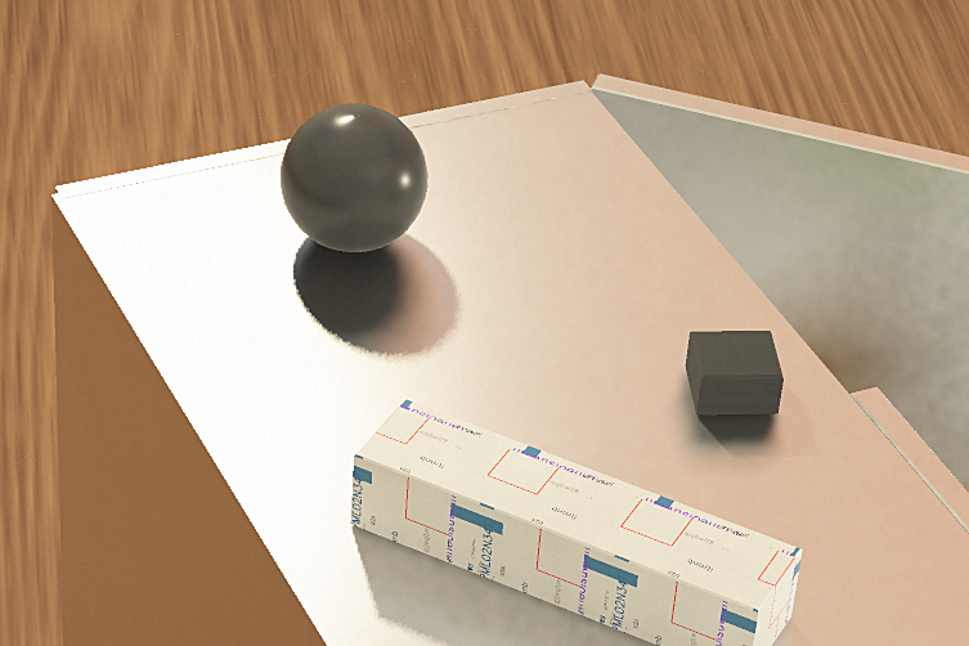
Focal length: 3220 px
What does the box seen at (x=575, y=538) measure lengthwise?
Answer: roughly 0.19 m
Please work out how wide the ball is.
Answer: roughly 0.07 m
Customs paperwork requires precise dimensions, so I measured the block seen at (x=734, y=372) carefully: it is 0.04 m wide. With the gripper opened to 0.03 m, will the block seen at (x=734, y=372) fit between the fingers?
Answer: no
